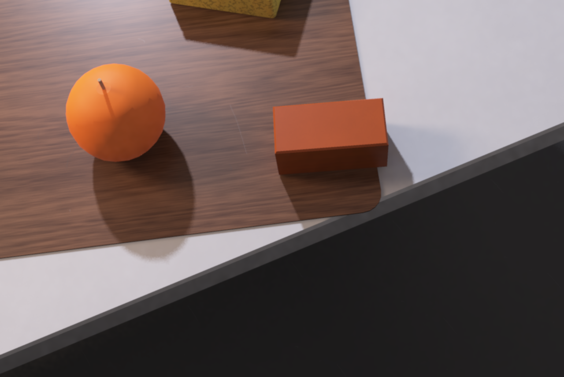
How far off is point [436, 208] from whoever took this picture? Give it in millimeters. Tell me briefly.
Estimated at 1409 mm.
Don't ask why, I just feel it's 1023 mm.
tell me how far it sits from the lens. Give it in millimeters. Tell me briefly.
The camera is 1409 mm from point [436, 208].
